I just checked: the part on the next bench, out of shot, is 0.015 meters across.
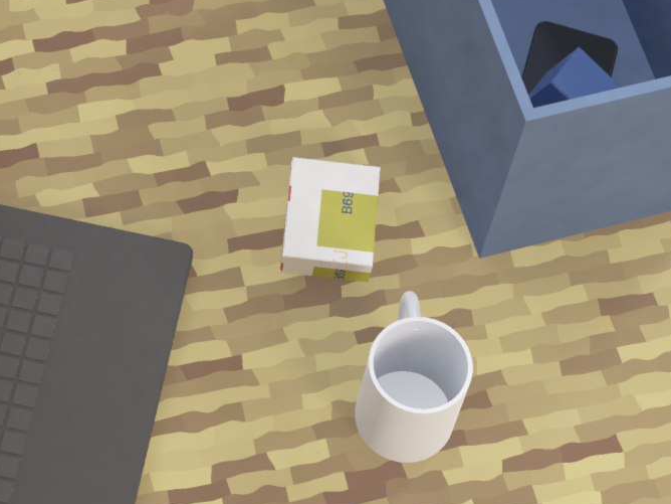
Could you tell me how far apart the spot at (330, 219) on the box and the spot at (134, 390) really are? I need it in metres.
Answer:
approx. 0.2 meters
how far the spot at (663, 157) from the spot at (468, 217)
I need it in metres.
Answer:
approx. 0.16 meters
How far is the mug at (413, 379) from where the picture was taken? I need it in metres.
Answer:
approx. 1.89 meters
